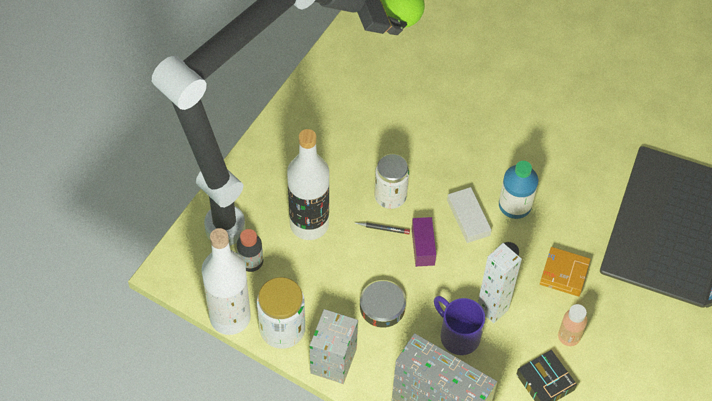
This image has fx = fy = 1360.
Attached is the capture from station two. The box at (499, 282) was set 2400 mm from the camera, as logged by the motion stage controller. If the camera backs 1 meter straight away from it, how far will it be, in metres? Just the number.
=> 3.4
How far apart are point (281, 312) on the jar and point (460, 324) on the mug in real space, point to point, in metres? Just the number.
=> 0.35
